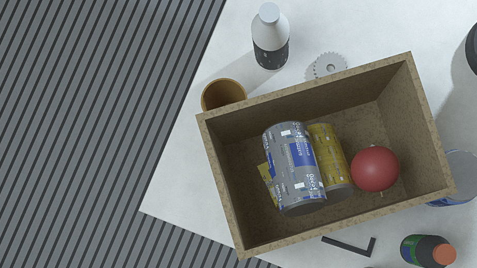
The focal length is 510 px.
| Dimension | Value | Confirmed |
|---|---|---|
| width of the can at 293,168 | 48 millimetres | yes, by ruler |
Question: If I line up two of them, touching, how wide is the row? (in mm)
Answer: That would be 96 millimetres.

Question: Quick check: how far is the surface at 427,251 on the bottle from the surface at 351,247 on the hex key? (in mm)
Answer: I get 121 millimetres.

